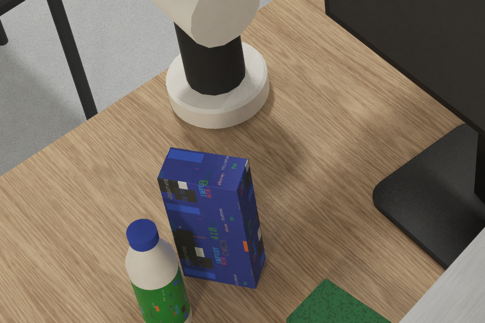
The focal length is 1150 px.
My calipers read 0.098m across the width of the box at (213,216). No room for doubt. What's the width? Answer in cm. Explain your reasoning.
Physical size = 9.8 cm (your figure)
So the width is 9.8 cm.
